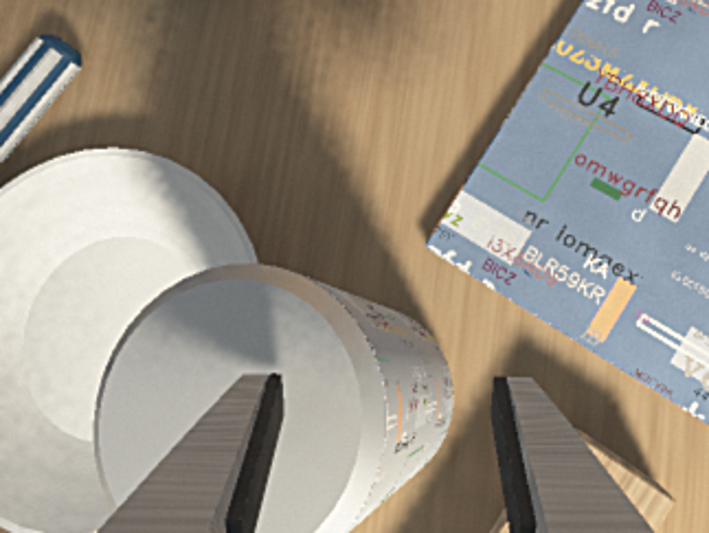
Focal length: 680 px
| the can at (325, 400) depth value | 14 cm |
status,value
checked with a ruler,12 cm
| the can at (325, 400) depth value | 12 cm |
